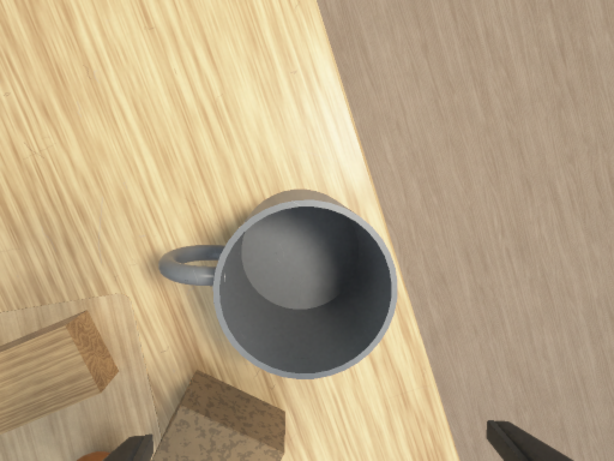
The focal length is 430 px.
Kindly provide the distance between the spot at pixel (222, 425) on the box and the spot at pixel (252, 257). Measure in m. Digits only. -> 0.108
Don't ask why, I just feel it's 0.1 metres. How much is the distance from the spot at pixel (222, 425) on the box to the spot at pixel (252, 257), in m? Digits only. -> 0.108
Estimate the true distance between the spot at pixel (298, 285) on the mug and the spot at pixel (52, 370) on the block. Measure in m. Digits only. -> 0.166
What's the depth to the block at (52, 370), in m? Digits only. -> 0.276
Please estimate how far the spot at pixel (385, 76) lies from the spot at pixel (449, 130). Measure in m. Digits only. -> 0.209
